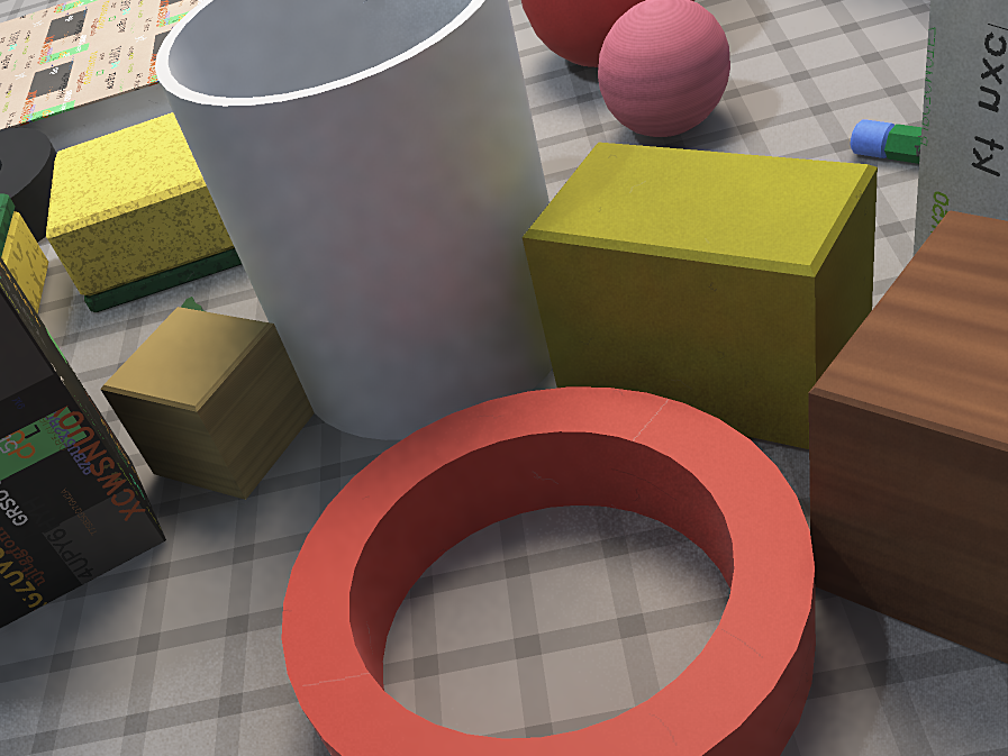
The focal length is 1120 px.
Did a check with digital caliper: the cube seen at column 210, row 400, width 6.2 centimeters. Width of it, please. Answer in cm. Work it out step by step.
Physical span = 6.2 cm (given)
No estimate is needed, so the answer is 6.2 cm.
